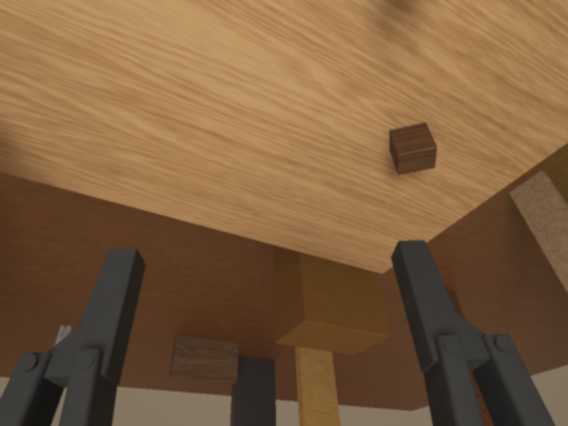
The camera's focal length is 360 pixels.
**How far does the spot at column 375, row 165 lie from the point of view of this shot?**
21.1 inches.

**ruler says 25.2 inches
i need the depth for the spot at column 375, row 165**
25.2 inches.

